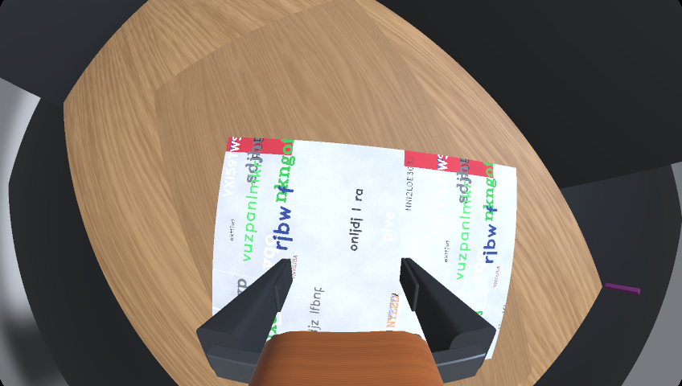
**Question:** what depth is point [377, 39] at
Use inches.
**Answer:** 8.9 inches

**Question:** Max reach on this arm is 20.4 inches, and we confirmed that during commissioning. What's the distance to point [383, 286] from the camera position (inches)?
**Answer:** 7.8 inches

